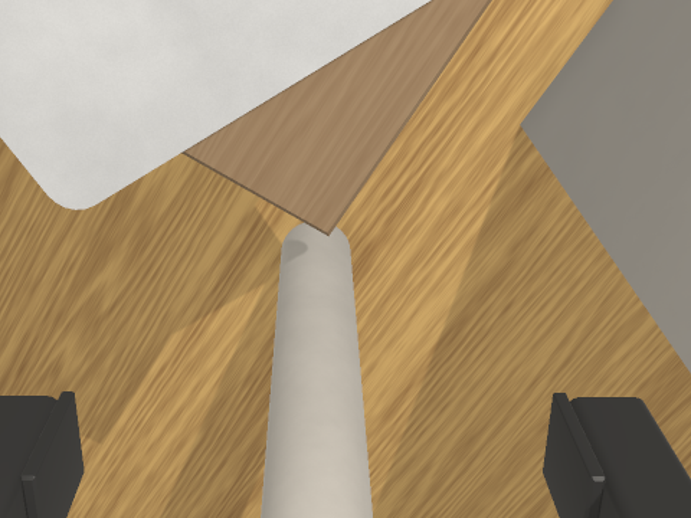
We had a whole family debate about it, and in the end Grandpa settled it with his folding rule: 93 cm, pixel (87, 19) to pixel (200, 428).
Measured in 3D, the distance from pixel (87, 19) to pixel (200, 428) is 93 cm.
